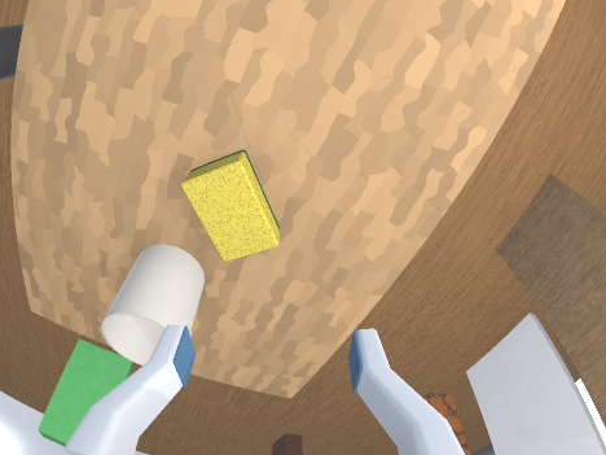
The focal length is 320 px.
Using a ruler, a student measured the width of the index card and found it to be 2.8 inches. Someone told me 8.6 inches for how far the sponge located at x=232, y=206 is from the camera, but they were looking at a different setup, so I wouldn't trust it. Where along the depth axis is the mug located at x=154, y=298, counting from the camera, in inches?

11.1 inches

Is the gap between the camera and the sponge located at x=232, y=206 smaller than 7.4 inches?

nope

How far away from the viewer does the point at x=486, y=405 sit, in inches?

71 inches

